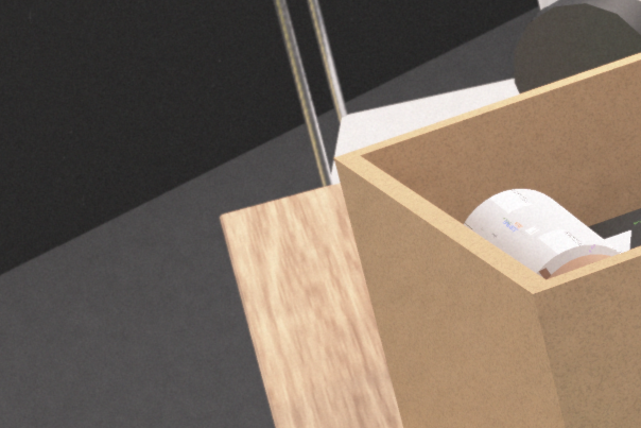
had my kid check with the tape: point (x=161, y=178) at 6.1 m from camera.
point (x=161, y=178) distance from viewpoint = 6.1 m
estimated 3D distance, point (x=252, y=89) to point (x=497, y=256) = 4.36 m
